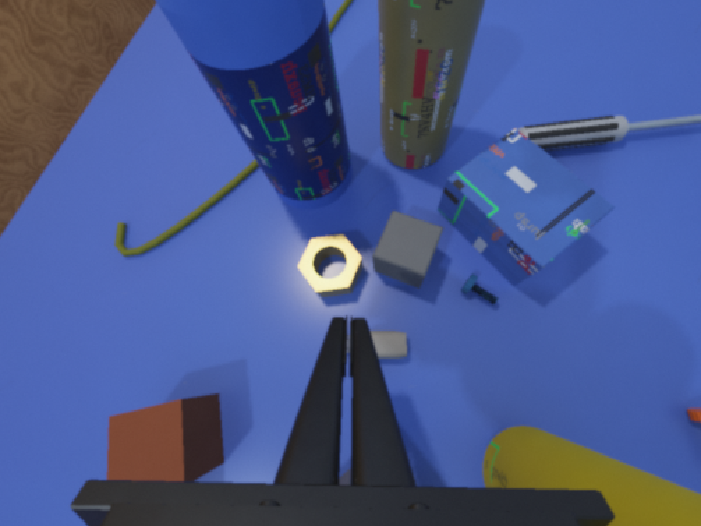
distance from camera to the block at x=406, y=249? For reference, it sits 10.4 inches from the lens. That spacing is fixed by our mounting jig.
10.4 inches.
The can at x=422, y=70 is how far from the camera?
The camera is 8.8 inches from the can at x=422, y=70.
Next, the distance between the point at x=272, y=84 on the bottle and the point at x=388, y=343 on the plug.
Straight line: 8.3 inches.
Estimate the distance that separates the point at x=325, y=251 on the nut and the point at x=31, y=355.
Straight line: 12.5 inches.
